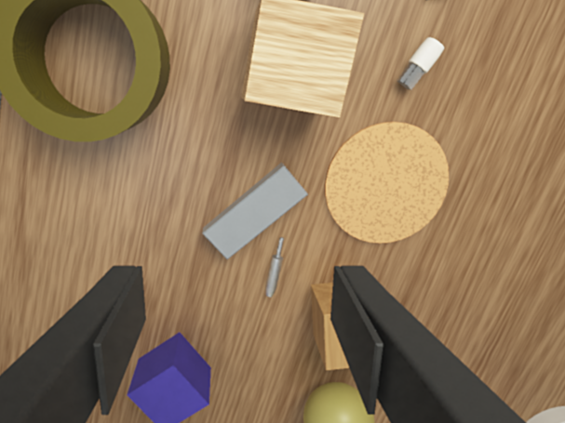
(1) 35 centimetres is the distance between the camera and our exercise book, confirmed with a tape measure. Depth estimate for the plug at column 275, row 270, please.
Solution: Depth: 34.9 centimetres.
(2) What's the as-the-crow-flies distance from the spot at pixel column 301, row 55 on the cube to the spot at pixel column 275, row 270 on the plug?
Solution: I'd say 17.5 centimetres.
